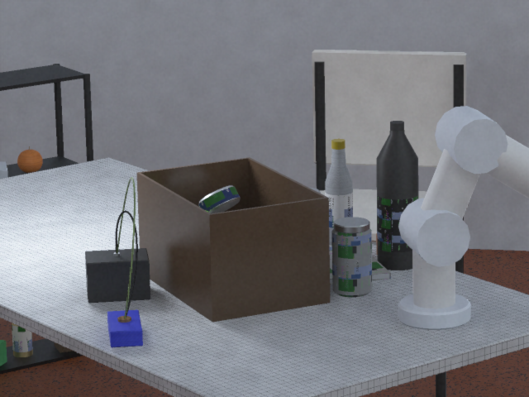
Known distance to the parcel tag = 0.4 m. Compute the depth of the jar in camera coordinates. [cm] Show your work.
True size ≈ 16.1 cm
Endpoints: (351, 217), (351, 296)
Apparent size = 296 - 217 = 79 px
Focal length ≈ 2290 px
Depth = focal length * true size / apparent size = 2290 * 16.1 / 79 = 466.7 cm
